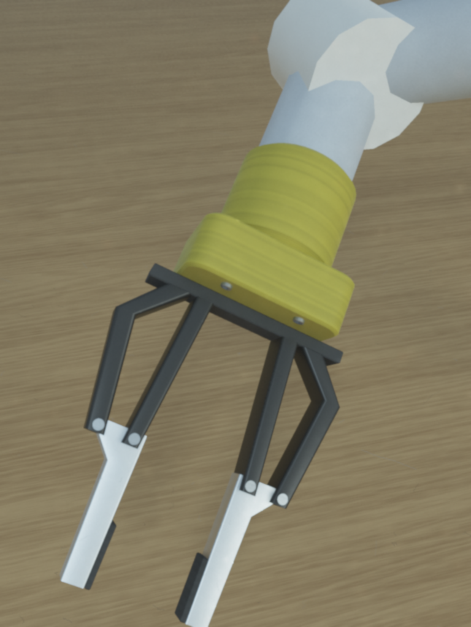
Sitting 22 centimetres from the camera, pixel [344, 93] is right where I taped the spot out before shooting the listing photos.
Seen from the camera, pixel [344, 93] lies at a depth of 22 centimetres.
